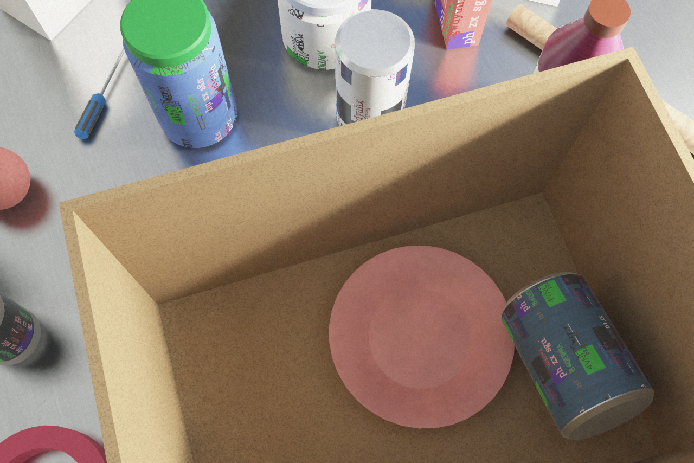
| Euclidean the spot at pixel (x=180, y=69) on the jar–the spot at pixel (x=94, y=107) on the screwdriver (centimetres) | 16 |
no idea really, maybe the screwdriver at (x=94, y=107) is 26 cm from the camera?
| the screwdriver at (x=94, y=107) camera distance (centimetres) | 70 |
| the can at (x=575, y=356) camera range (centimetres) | 53 |
